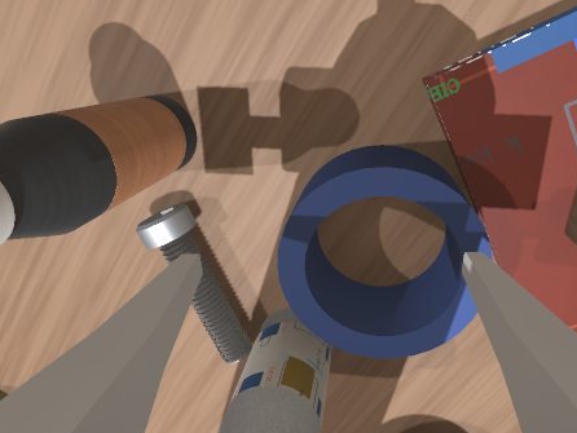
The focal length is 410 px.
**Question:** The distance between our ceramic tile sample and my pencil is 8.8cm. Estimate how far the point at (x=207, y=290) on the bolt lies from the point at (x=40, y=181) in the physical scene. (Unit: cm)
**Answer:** Around 13 cm, point to point.

